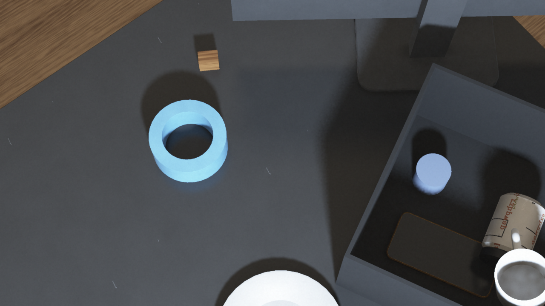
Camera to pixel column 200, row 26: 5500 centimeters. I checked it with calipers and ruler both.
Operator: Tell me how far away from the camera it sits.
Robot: 5500 centimeters can't be right. It looks like about 144 centimeters.
